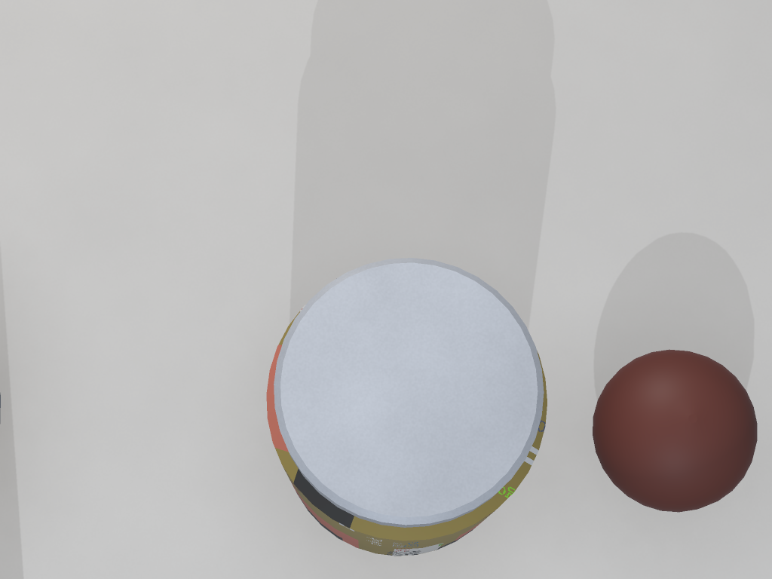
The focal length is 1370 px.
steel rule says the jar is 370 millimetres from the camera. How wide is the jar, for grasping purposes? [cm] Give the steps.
Depth ≈ 37.0 cm (given)
Endpoints: (290, 480), (524, 324)
Apparent span = √((524 - 290)² + (480 - 324)²) = 281 px
Real span = depth × apparent span / focal length = 37.0 × 281 / 1370 = 7.6 cm
